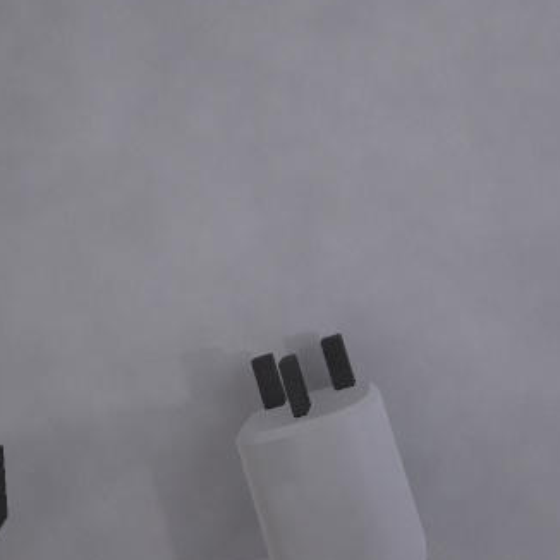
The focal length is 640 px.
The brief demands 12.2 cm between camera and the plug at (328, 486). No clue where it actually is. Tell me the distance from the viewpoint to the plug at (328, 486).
16.8 cm
